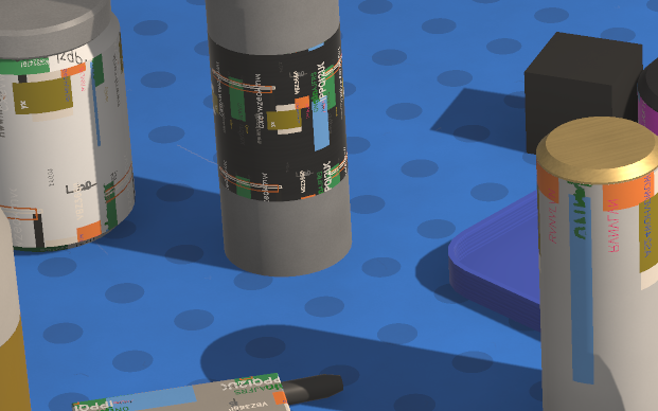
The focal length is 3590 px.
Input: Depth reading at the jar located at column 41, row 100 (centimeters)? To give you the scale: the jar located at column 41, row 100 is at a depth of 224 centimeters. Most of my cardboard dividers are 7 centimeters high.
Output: 224
